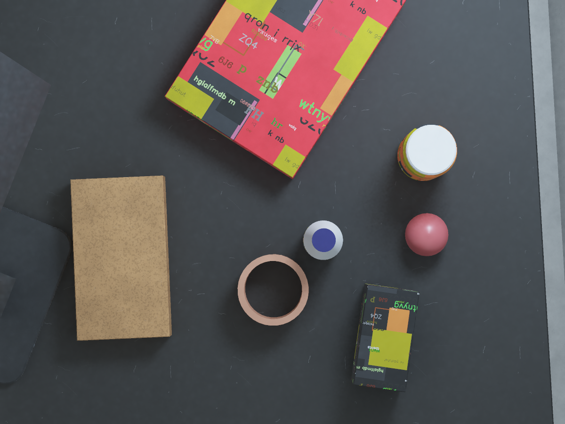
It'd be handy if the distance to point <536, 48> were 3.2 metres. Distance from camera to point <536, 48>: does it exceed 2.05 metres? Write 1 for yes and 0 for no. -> 1
